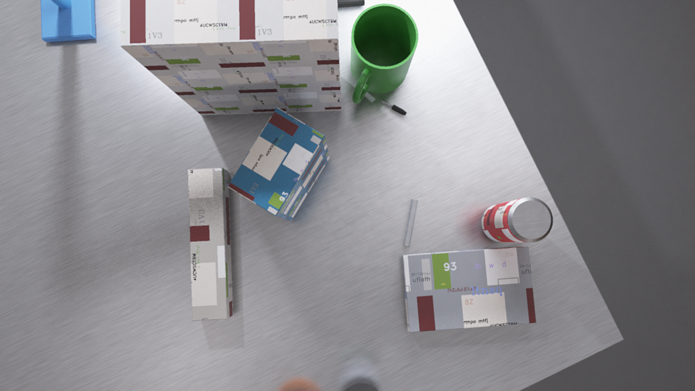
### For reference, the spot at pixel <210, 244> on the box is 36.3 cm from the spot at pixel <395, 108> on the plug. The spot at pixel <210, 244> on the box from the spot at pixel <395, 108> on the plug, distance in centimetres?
It's 36.3 cm.

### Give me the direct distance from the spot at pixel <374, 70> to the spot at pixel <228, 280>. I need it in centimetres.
I get 38.8 cm.

